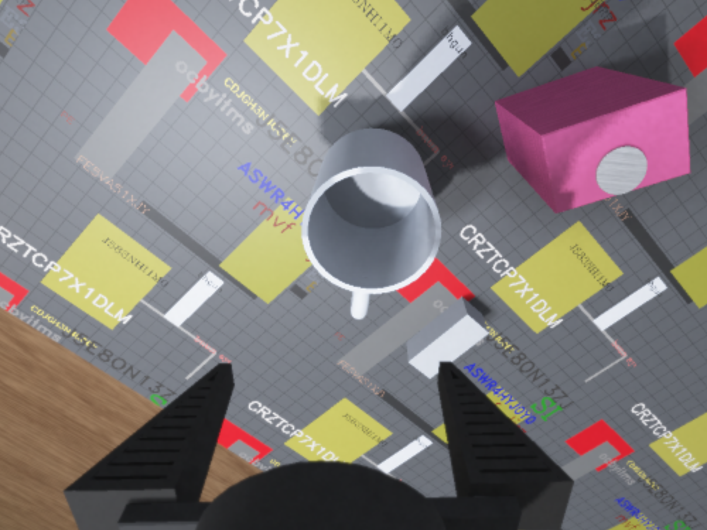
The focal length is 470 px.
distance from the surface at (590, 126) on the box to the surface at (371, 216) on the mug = 15.6 centimetres
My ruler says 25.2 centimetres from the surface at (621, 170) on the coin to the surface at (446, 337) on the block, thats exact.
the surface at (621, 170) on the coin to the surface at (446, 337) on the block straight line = 25.2 centimetres
